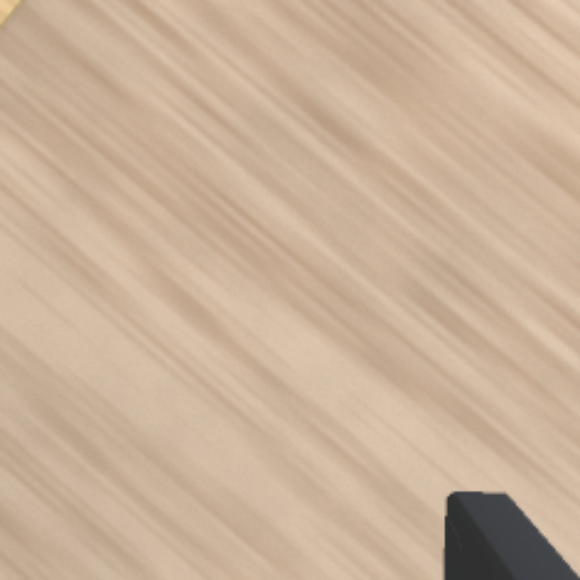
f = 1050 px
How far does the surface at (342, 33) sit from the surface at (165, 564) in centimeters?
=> 14.6
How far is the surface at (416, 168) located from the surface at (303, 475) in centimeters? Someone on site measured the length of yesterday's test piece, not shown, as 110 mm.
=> 8.5
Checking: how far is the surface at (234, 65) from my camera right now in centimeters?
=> 27.3
